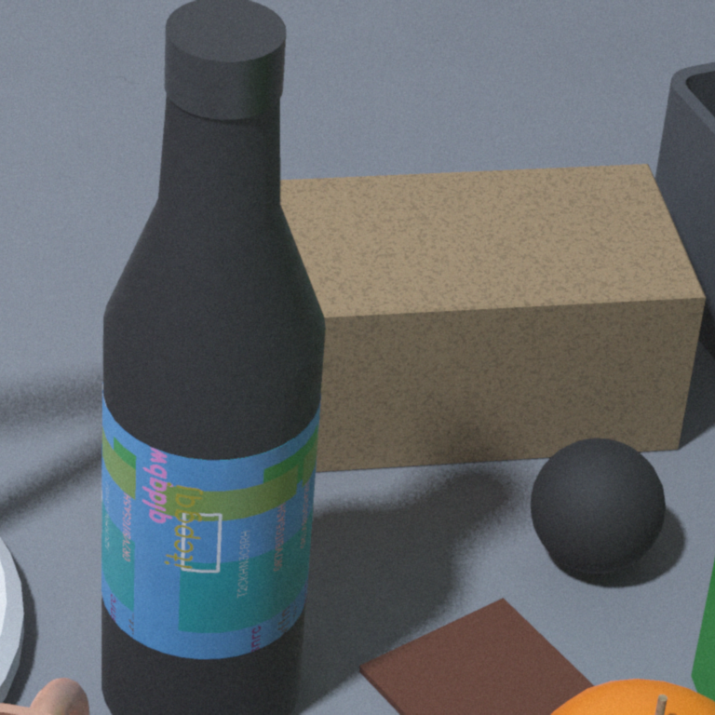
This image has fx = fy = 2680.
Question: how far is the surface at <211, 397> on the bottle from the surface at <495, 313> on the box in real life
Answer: approx 17.7 centimetres

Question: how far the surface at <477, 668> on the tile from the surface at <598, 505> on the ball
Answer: My estimate is 6.3 centimetres.

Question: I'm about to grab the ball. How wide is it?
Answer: roughly 4.2 centimetres

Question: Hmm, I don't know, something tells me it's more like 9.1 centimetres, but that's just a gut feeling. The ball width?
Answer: Around 4.2 centimetres across.

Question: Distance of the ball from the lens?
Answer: Approximately 83 centimetres.

